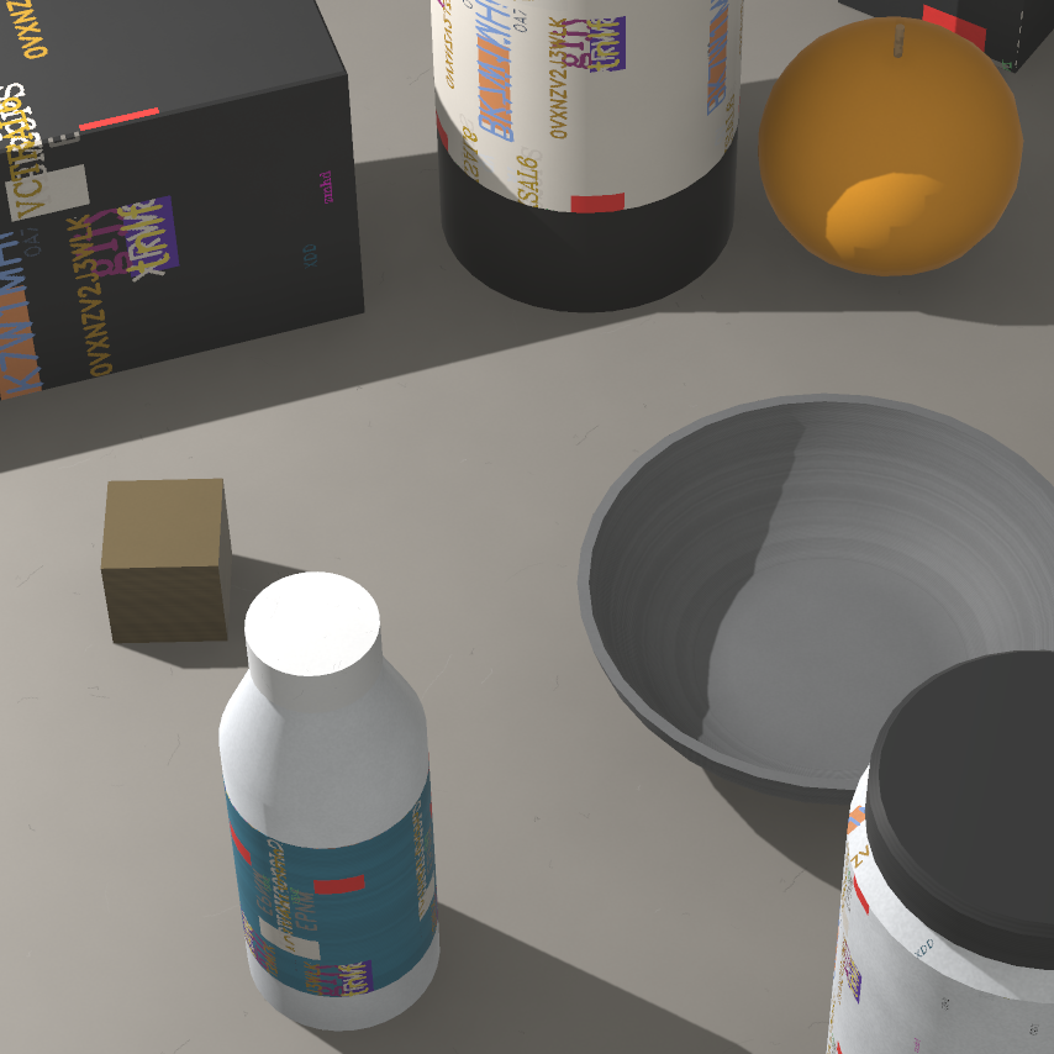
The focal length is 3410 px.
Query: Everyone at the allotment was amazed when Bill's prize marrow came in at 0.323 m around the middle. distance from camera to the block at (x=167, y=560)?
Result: 0.895 m
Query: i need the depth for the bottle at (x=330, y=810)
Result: 0.767 m
